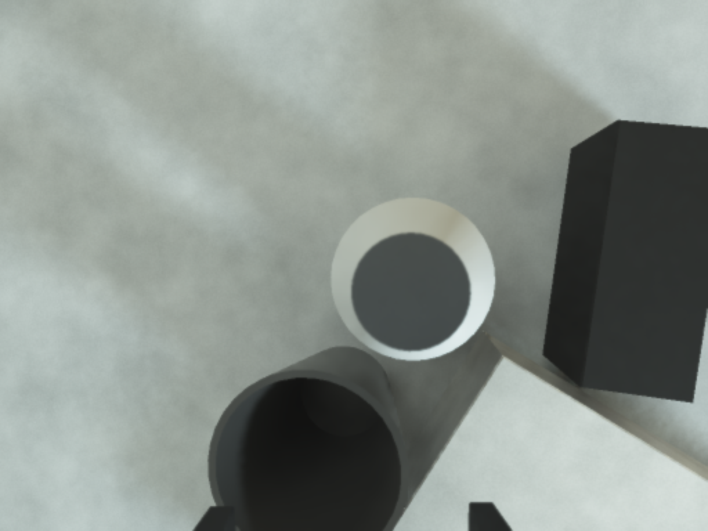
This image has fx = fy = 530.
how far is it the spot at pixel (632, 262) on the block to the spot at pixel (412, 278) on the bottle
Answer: Around 13 cm, point to point.
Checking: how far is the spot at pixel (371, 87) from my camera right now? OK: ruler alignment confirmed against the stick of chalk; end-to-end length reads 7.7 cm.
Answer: Maybe 29.1 cm.
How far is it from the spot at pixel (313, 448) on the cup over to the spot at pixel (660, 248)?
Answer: They're about 18.9 cm apart.
